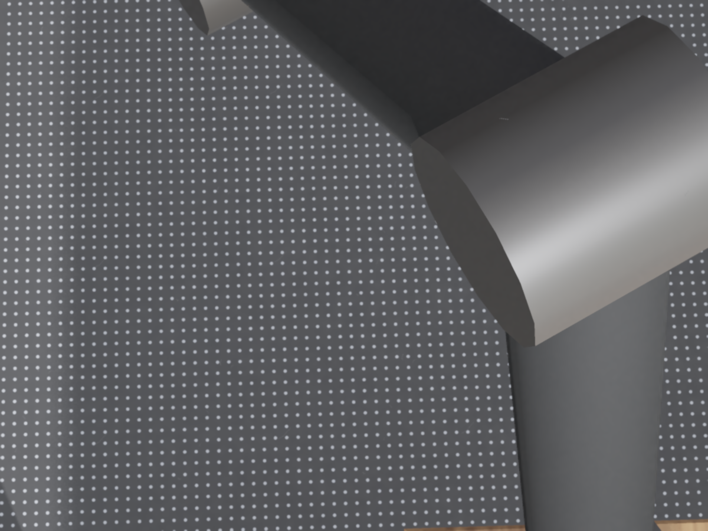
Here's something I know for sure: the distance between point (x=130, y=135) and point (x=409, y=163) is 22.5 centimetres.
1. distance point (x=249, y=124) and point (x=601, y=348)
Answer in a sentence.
The segment joining point (x=249, y=124) and point (x=601, y=348) has a length of 115.8 centimetres.
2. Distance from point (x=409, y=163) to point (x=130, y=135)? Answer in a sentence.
A string stretched from point (x=130, y=135) to point (x=409, y=163) would measure 22.5 centimetres.
